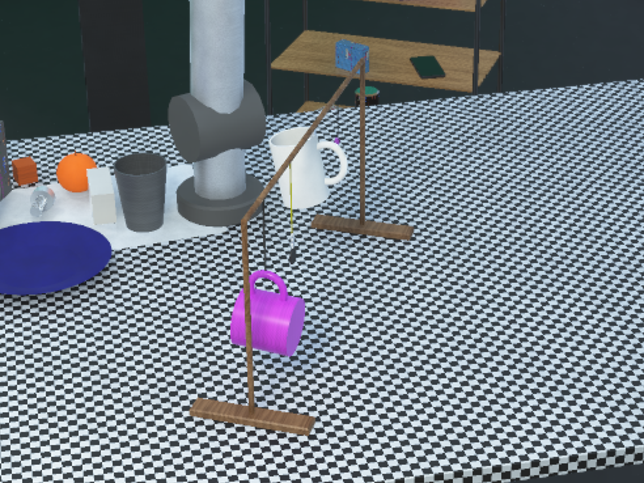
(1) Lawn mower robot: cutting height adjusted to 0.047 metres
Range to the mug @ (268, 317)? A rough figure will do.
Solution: About 1.9 metres.
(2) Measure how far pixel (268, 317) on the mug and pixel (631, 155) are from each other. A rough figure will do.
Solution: About 1 metre.
